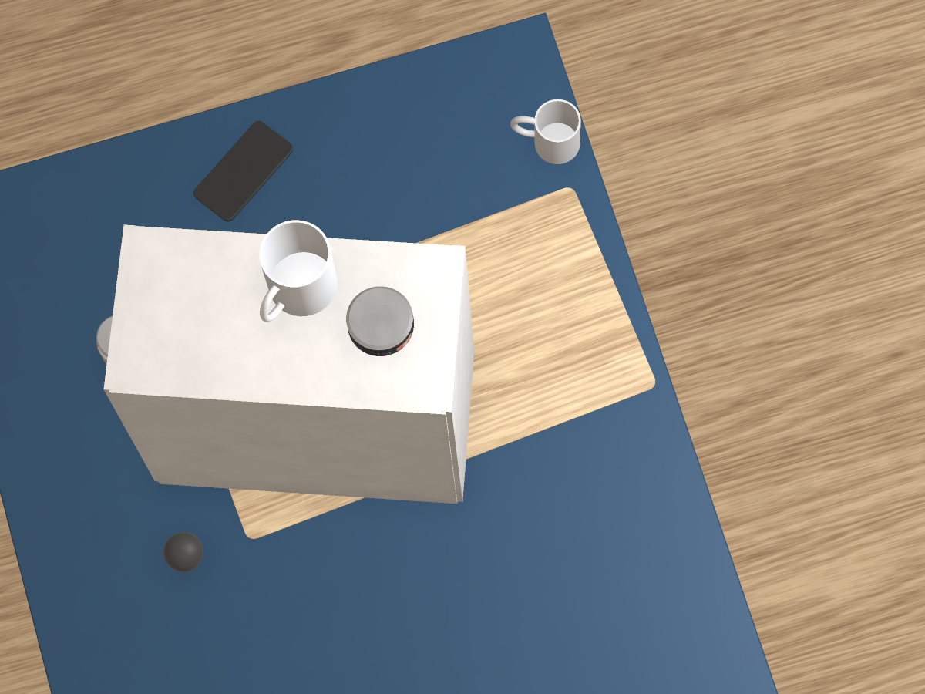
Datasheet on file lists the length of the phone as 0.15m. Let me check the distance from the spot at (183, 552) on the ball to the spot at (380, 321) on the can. 0.56m
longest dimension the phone 0.15m
